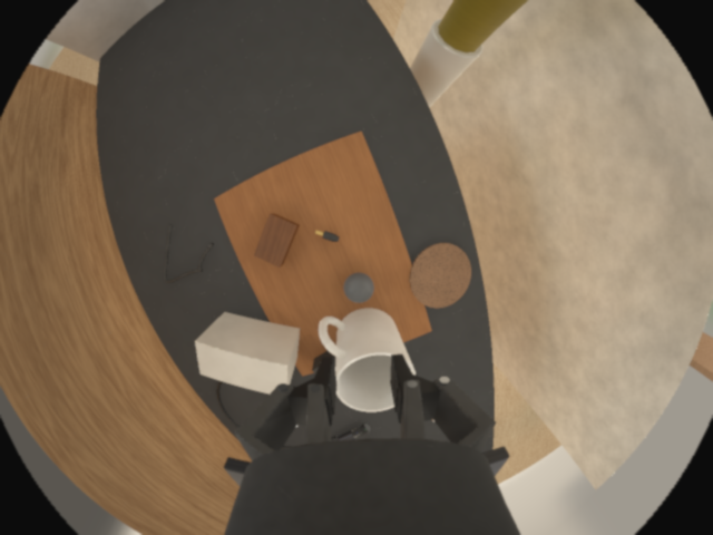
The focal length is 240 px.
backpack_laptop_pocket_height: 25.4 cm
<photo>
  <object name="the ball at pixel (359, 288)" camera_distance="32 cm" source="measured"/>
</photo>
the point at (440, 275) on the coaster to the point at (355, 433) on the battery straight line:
37.2 cm
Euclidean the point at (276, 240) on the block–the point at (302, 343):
18 cm
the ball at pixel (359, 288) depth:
32 cm
